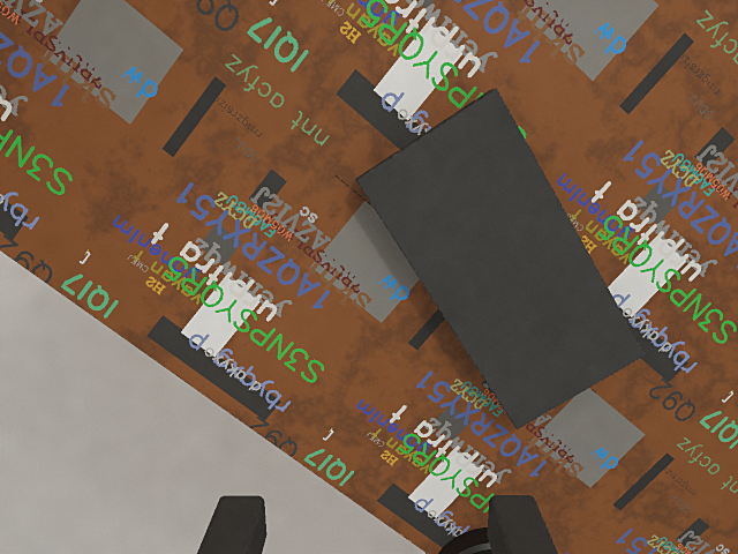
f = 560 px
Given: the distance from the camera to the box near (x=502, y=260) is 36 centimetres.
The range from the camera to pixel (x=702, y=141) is 36.6 centimetres.
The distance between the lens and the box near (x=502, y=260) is 36 centimetres.
